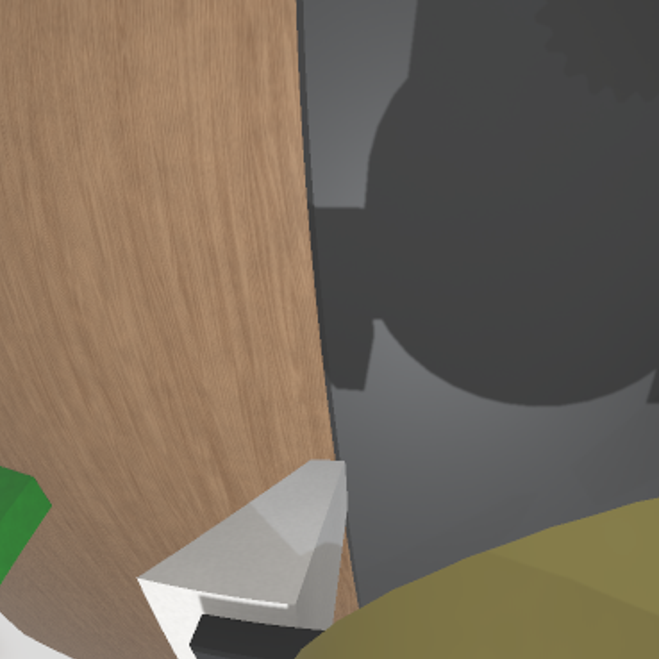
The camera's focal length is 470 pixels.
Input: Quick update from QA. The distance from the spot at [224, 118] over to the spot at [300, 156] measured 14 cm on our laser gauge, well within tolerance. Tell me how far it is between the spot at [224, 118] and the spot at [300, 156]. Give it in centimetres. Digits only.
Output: 14
